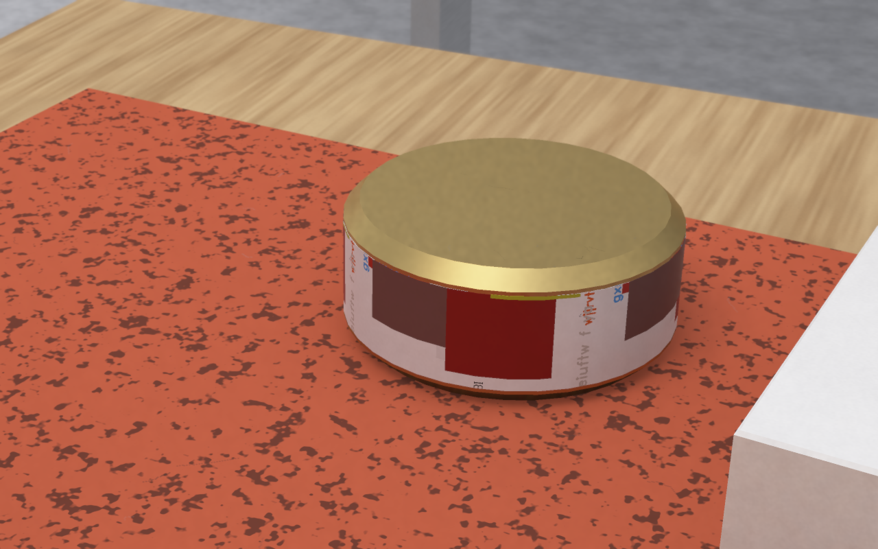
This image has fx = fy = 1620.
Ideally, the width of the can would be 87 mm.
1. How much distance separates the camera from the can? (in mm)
approximately 366 mm
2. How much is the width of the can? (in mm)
approximately 82 mm
